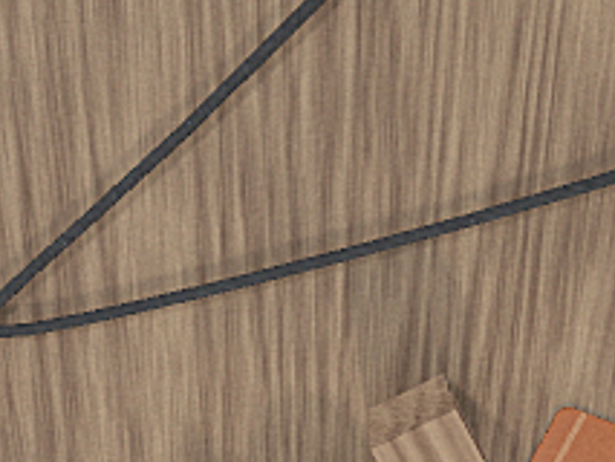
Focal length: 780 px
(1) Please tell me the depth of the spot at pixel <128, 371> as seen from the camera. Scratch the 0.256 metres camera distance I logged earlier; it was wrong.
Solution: about 0.187 metres
